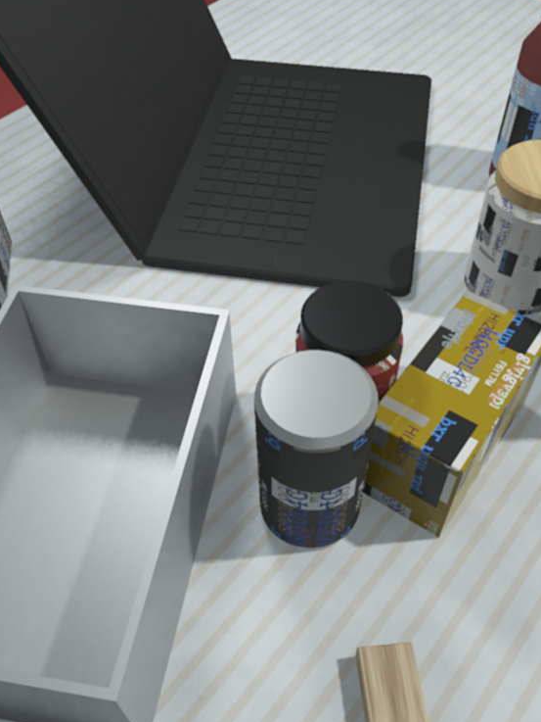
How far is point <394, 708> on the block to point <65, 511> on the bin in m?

0.238m.

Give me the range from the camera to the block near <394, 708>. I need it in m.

0.371m.

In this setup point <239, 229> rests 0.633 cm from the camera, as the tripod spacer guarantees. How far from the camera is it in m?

That 0.633 cm doesn't fit this picture. I'd estimate 0.633m.

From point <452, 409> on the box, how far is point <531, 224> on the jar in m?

0.17m.

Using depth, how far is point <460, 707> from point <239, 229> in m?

0.415m.

